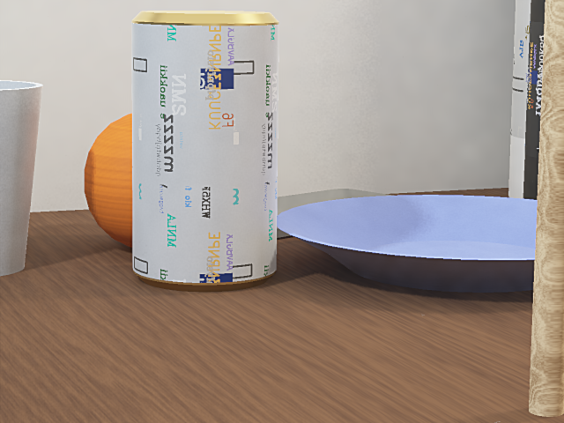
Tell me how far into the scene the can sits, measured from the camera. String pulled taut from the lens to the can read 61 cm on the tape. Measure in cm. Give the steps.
Depth = 61.0 cm (given)
So the depth is 61.0 cm.
